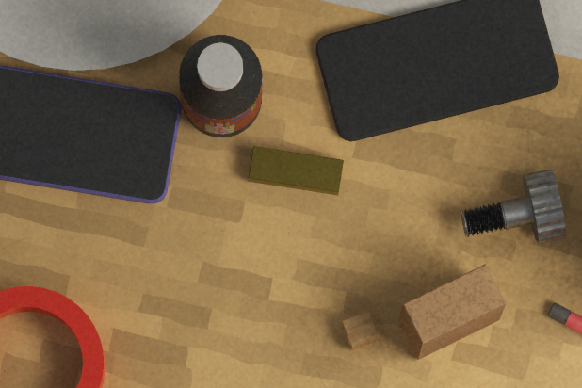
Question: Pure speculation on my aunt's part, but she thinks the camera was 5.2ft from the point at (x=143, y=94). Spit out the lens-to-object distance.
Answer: approximately 10.4ft

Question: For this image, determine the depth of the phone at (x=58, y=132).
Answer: approximately 10.4ft

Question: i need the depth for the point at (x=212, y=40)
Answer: approximately 10.1ft

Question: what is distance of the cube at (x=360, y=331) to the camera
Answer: approximately 10.3ft

